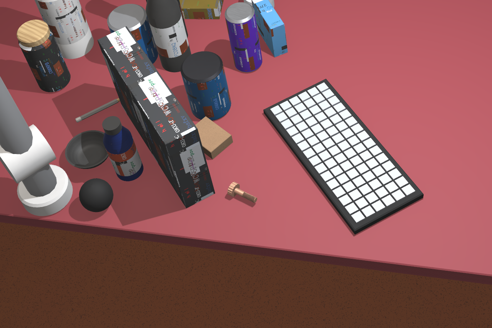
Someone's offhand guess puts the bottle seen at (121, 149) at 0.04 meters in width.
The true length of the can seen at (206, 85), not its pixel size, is 0.12 meters.
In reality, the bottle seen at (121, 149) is 0.05 meters wide.
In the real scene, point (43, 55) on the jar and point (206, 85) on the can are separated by 0.32 meters, point to point.
